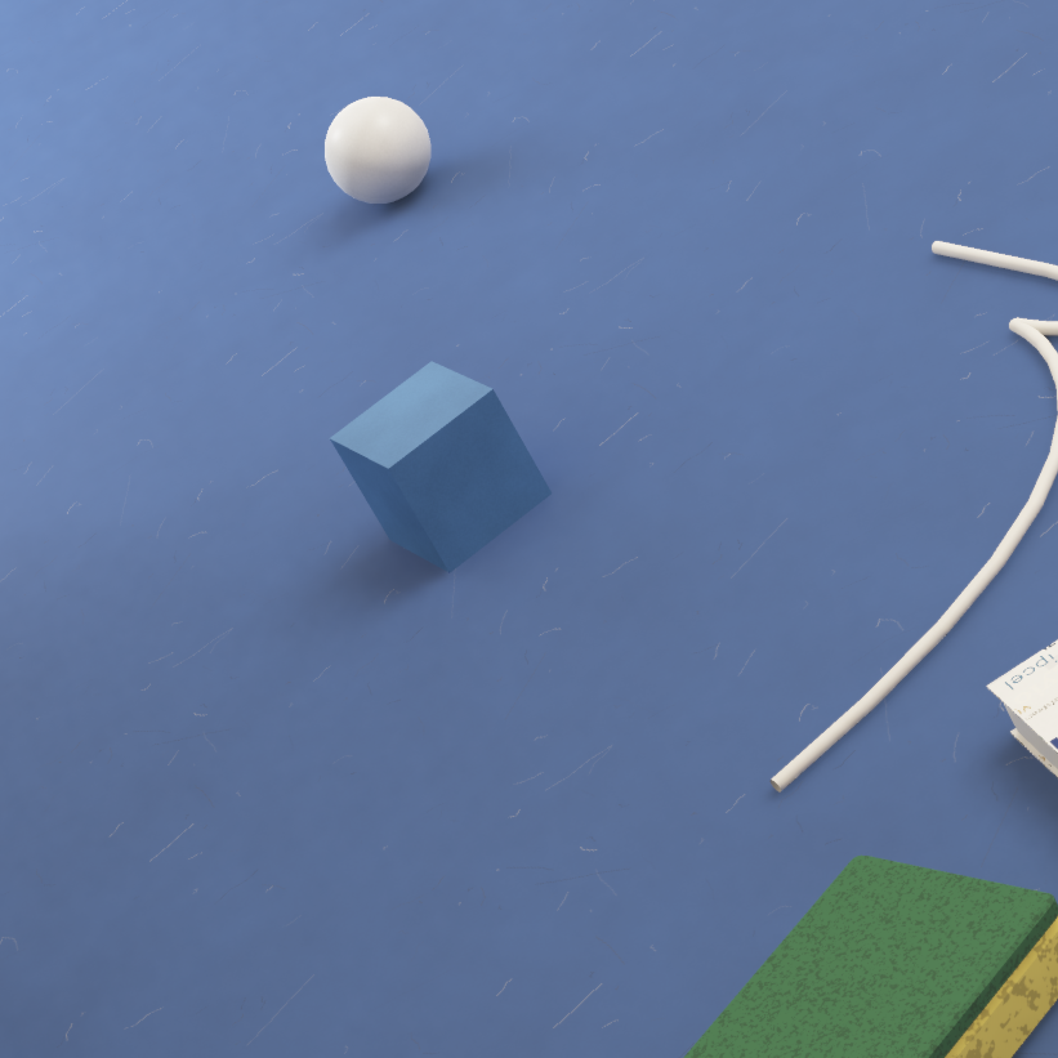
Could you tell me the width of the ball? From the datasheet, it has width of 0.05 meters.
0.05 meters

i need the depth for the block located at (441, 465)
1.47 meters

